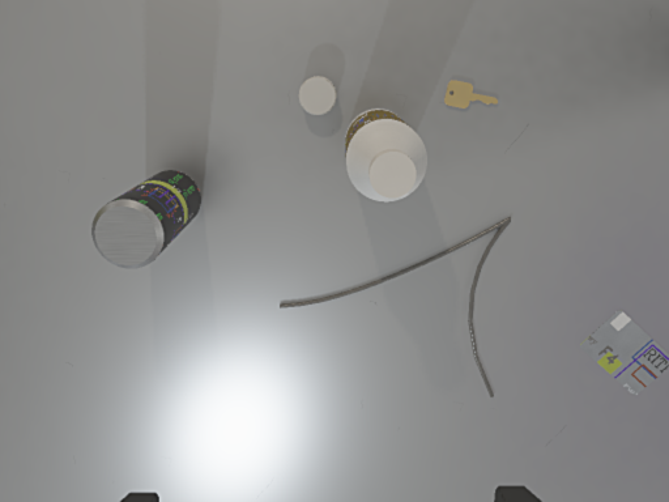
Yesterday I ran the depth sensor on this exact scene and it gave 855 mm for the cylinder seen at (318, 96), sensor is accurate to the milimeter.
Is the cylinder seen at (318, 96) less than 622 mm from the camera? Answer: no
